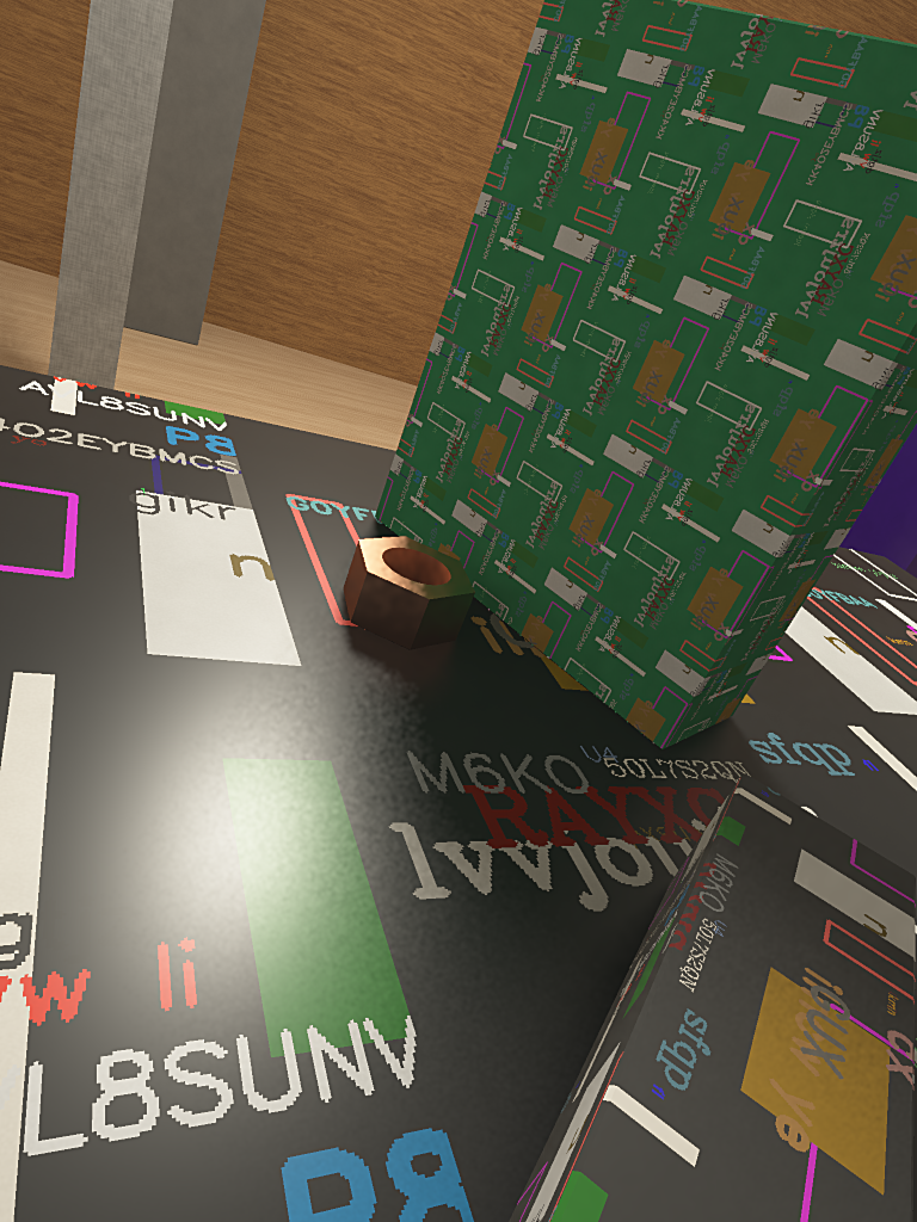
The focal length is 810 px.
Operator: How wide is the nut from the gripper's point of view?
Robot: Approx. 0.043 m.
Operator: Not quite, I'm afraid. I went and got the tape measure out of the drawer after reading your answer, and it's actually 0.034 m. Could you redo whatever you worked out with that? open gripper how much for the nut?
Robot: 0.034 m.
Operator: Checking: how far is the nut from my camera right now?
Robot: Approx. 0.211 m.
